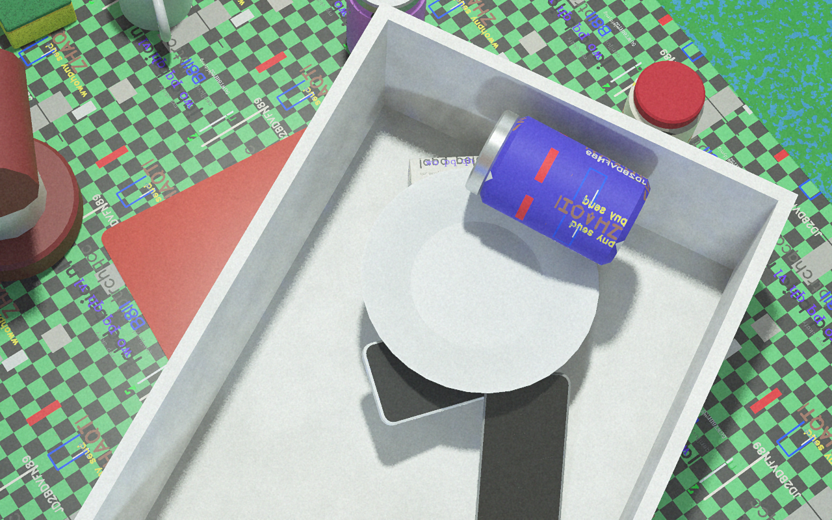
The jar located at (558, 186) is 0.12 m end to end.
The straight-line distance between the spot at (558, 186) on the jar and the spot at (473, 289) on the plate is 0.11 m.
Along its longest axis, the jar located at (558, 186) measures 0.12 m.
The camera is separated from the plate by 1.17 m.
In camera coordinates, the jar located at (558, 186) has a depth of 1.12 m.
